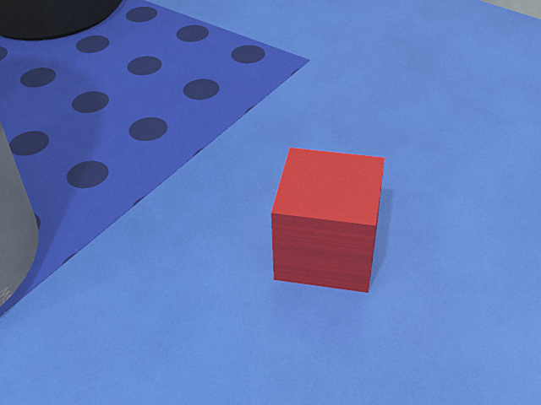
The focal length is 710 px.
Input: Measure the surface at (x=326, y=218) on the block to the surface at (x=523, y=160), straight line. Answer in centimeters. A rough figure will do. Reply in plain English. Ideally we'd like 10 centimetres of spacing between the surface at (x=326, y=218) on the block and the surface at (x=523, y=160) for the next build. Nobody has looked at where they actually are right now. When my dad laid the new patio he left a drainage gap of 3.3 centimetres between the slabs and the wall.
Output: Just about 11 centimetres.
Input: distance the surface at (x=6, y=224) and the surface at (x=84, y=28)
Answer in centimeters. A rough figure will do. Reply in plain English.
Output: Straight line: 16 centimetres.
